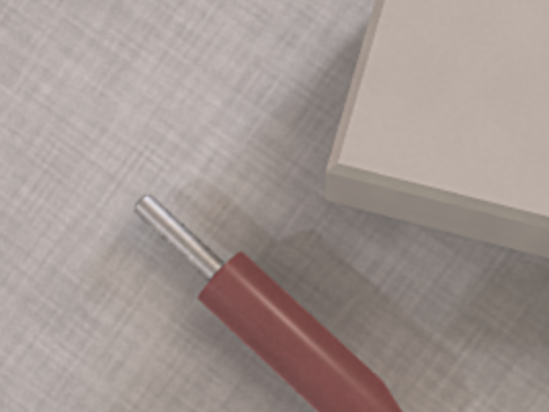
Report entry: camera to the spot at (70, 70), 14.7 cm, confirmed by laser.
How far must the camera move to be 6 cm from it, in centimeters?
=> 8.7
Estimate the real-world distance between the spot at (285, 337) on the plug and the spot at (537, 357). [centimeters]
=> 3.5
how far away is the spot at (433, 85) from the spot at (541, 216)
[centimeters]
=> 1.9
